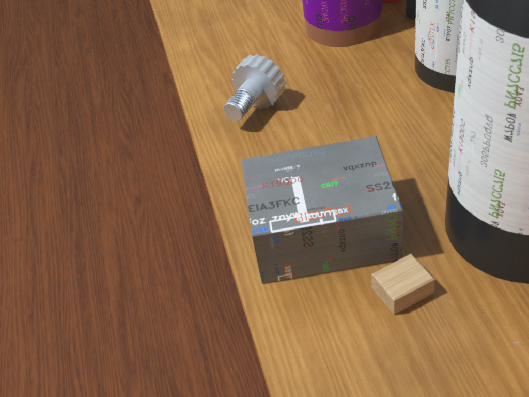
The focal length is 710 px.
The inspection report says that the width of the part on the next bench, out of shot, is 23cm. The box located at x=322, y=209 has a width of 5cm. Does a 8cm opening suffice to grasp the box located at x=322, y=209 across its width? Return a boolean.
True
